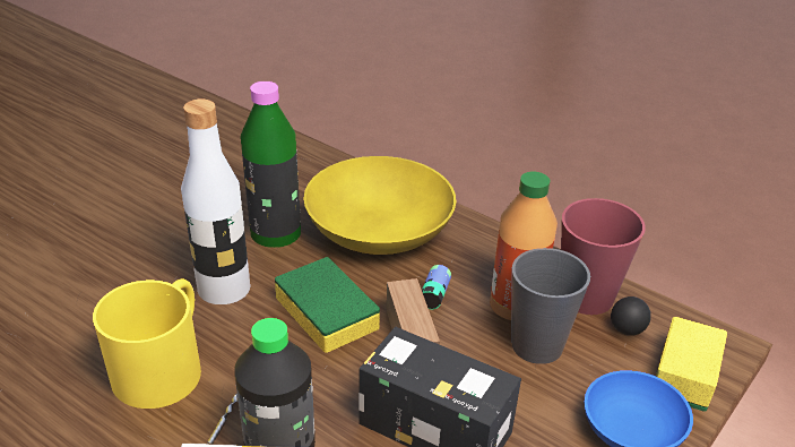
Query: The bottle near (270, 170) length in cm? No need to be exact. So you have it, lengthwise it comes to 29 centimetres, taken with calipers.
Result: 29 centimetres
